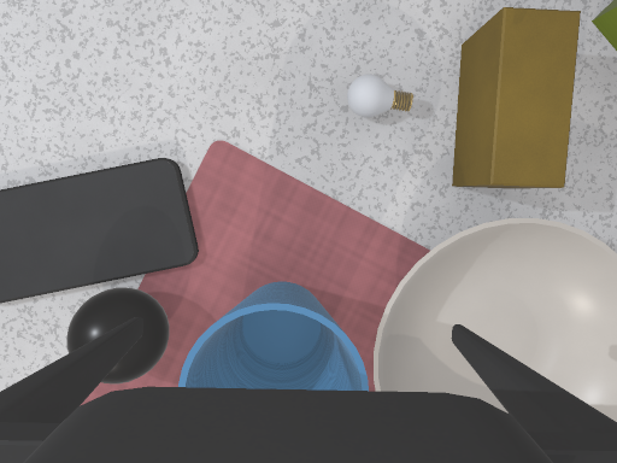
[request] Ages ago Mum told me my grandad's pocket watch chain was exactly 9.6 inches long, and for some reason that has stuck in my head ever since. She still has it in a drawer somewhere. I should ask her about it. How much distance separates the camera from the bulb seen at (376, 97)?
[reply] 9.9 inches
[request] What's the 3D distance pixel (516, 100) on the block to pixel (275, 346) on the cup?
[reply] 8.2 inches
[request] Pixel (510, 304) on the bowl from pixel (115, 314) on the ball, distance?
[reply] 9.9 inches
